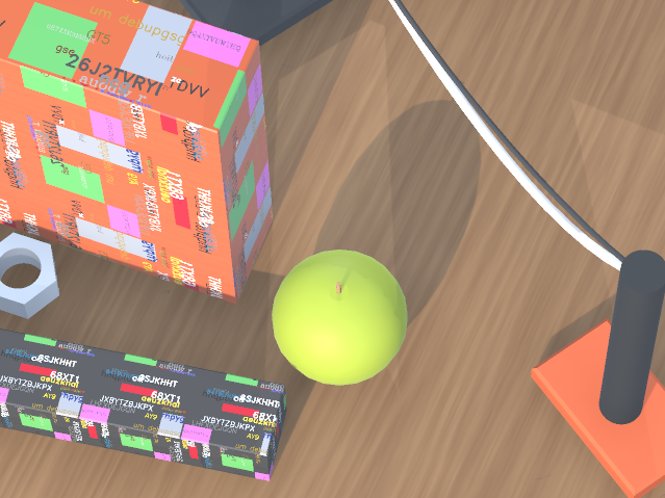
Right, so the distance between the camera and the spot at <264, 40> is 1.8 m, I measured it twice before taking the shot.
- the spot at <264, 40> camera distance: 1.8 m
